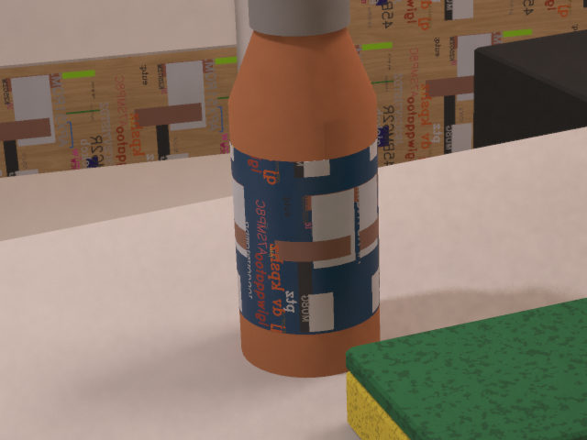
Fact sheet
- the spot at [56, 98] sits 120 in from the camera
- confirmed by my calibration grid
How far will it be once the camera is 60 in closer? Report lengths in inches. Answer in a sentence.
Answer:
It works out to 60 in.
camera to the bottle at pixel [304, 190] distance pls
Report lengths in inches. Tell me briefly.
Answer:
17.7 in.
